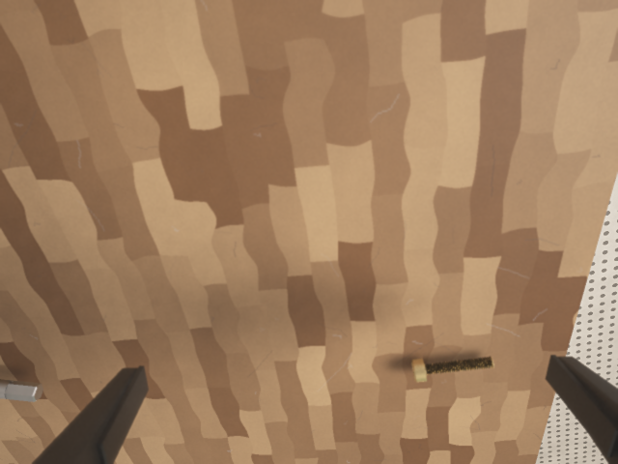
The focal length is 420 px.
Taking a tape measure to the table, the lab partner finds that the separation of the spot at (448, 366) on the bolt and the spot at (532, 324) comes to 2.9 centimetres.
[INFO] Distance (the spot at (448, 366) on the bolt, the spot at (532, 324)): 2.9 centimetres
